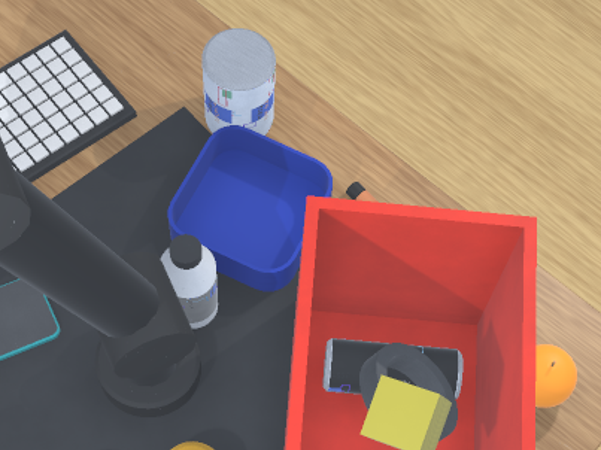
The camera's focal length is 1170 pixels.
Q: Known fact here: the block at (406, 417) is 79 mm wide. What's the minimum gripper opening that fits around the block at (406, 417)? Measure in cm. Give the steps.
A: Physical span = 7.9 cm (as stated)
So the width is 7.9 cm.
